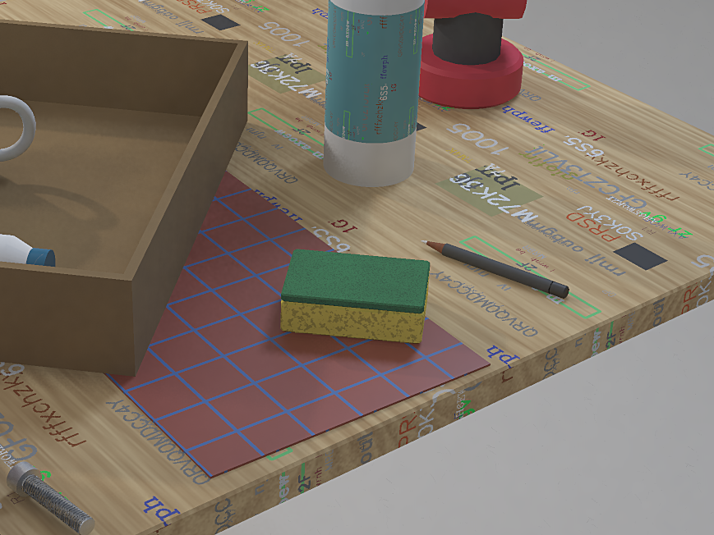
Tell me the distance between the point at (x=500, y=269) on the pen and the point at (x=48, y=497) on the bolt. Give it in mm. 409 mm
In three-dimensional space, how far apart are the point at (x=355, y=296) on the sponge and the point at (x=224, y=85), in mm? 270 mm
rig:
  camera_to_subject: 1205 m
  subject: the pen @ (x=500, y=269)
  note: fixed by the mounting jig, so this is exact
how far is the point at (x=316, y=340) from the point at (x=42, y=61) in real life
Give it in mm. 441 mm
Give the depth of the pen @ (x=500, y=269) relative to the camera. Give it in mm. About 1205 mm, going by the photo. Is 1205 m a typo?
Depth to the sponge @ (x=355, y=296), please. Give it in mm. 1115 mm
